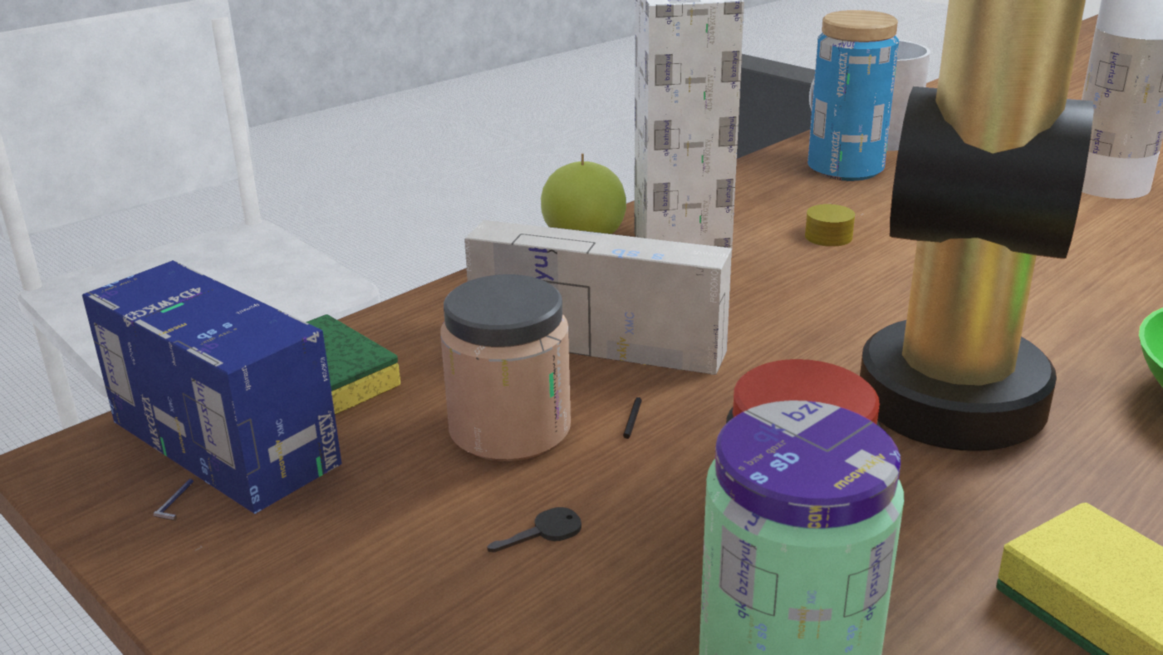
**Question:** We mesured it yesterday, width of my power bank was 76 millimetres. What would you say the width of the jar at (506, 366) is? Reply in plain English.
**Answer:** Measured across, the jar at (506, 366) comes to 76 millimetres.

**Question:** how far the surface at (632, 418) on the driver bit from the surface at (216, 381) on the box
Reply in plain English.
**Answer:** In the real scene, the surface at (632, 418) on the driver bit and the surface at (216, 381) on the box are separated by 262 millimetres, point to point.

